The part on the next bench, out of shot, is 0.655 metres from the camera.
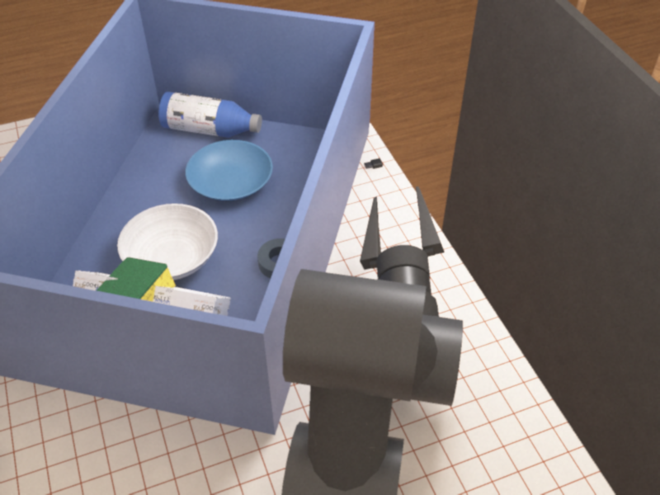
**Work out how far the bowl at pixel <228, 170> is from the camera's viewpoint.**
1.274 metres

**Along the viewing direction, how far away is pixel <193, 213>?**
1.167 metres

